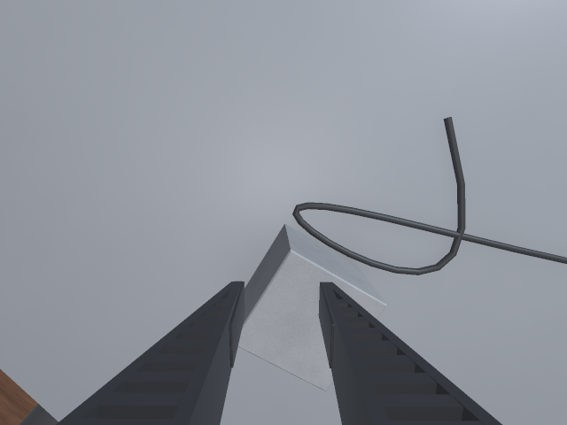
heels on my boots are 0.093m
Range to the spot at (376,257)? 0.21m
